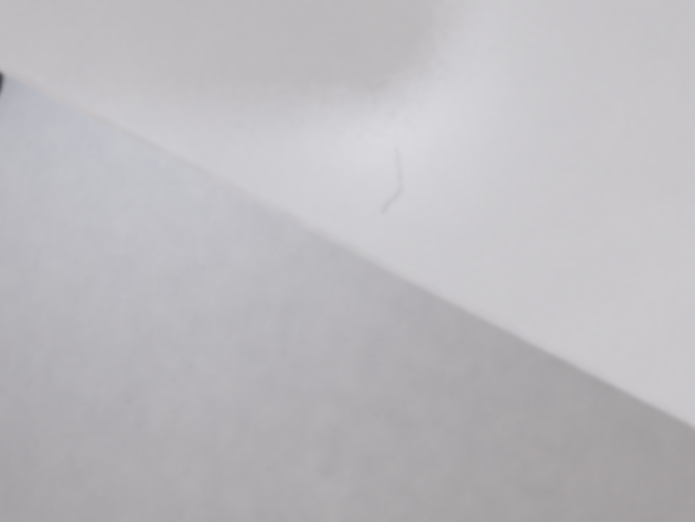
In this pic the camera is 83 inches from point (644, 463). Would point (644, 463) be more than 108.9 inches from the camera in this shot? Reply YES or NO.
NO
